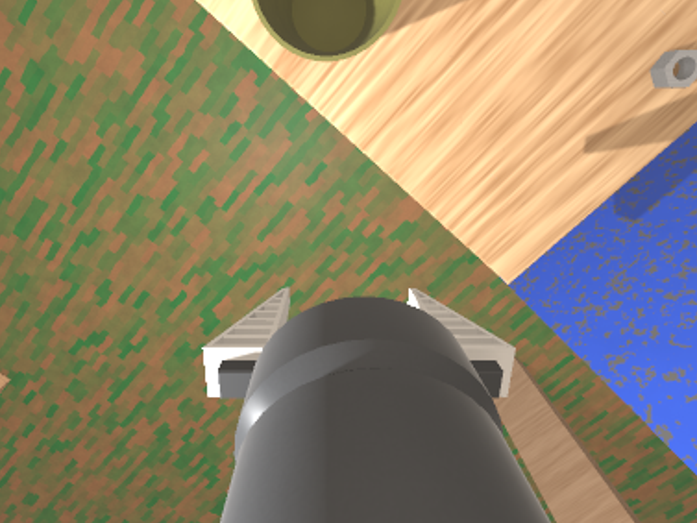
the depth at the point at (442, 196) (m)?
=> Looks like 0.319 meters.
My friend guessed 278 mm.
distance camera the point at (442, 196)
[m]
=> Approximately 0.319 meters.
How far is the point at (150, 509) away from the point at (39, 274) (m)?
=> Estimated: 1.204 meters.
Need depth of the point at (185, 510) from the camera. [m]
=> About 1.742 meters.
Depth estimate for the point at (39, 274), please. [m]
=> I'd estimate 1.255 meters.
